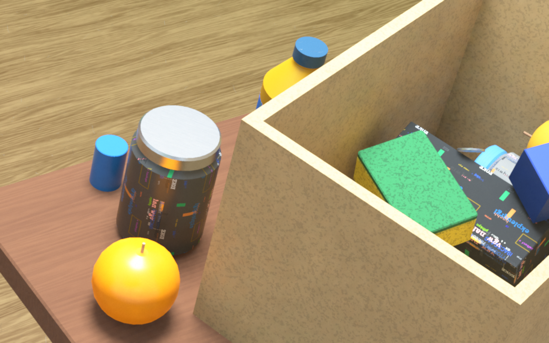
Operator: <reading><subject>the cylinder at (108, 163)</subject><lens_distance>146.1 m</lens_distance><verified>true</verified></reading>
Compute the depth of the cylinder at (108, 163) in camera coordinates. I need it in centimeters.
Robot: That 146.1 m doesn't fit this picture. I'd estimate 146.1 centimeters.
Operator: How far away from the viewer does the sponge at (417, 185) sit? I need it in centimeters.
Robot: Looks like 137.5 centimeters.
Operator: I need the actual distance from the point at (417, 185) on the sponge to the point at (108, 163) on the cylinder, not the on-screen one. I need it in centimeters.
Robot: I get 28.6 centimeters.
